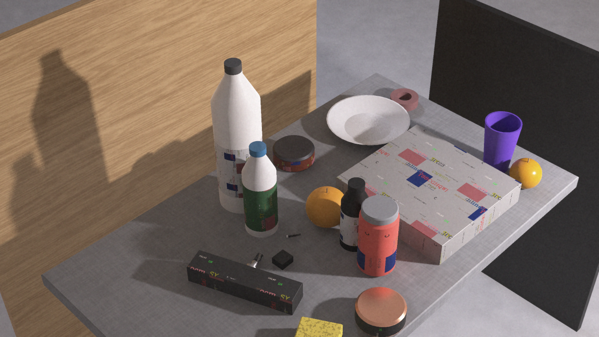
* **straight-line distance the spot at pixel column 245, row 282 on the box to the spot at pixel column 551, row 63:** 0.91m
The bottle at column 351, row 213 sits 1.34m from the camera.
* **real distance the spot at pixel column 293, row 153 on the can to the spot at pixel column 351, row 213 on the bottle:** 0.24m
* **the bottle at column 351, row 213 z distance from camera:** 1.34m
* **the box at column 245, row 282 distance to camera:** 1.3m
